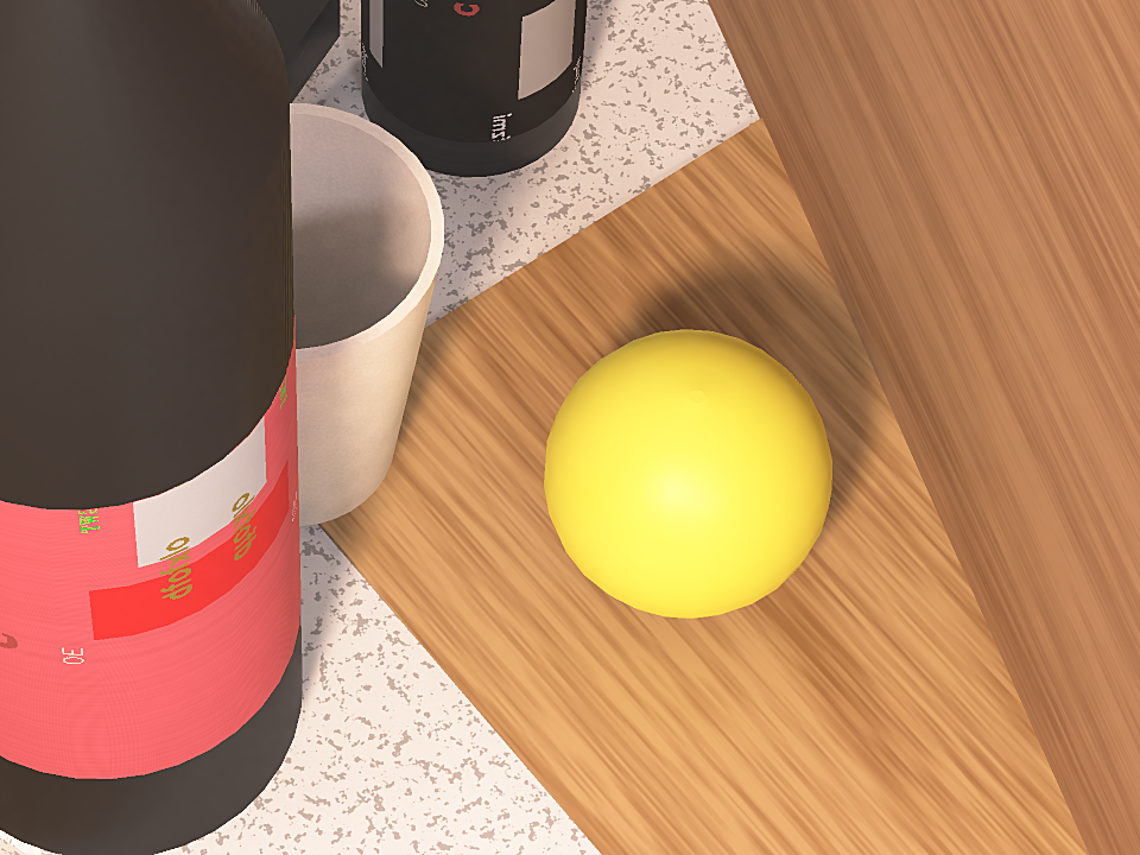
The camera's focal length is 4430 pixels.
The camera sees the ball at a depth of 99 centimeters.
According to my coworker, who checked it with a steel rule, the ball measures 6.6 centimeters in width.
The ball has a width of 6.6 centimeters.
